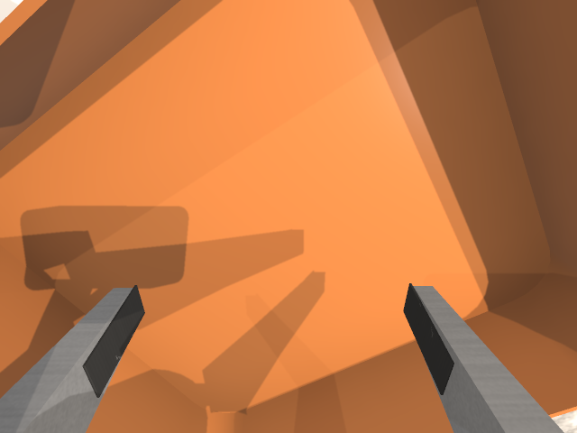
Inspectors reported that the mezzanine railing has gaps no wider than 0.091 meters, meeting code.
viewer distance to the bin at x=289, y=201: 0.152 meters
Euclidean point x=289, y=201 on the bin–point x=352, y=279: 0.058 meters
